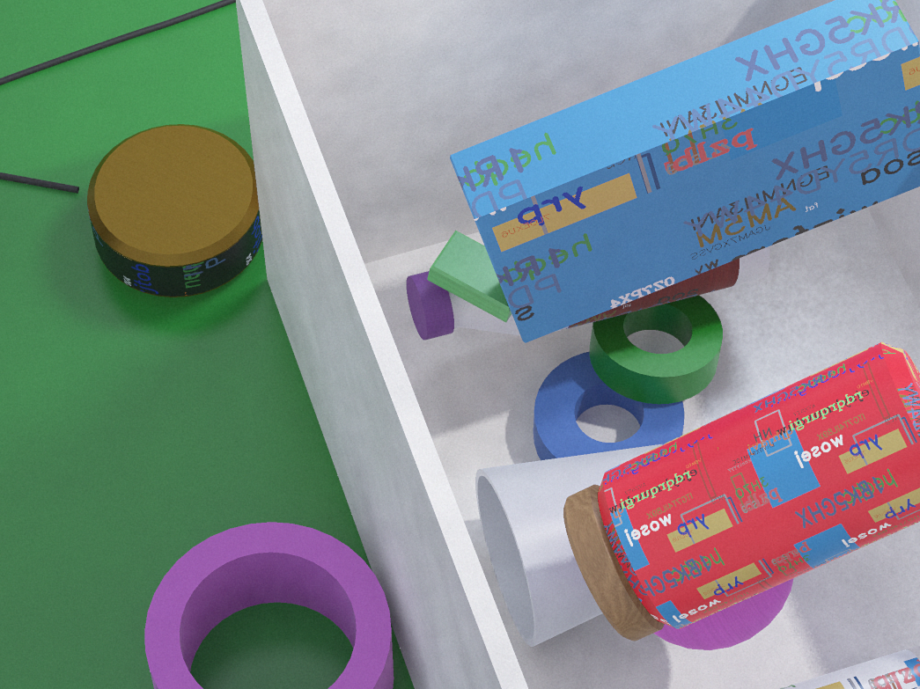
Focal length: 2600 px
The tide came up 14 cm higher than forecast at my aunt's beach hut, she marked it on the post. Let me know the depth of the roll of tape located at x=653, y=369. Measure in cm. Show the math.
Physical size: about 6.0 cm
Opposite edges: (596, 372), (722, 339)
Size in the image = sqrt((722 - 596)^2 + (372 - 339)^2) = 130 px
Depth = focal length * physical size / size in the image = 2600 * 6.0 / 130 = 120.0 cm
